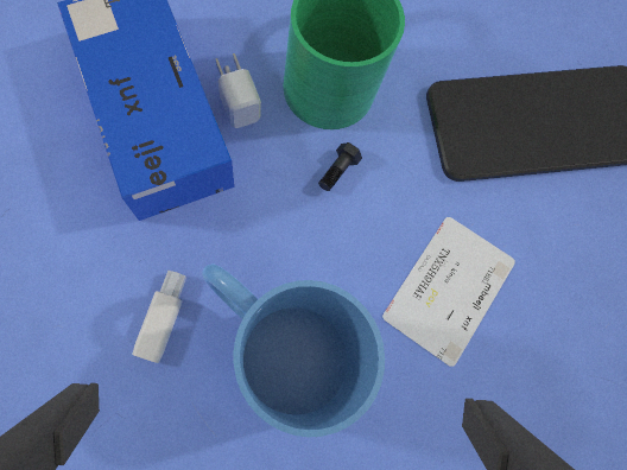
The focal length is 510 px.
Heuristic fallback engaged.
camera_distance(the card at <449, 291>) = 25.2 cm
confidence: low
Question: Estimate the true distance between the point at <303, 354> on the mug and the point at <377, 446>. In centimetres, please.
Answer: Roughly 7 cm.

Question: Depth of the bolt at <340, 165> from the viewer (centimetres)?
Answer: Roughly 34.4 cm.

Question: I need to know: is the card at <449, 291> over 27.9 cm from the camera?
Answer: Yes.

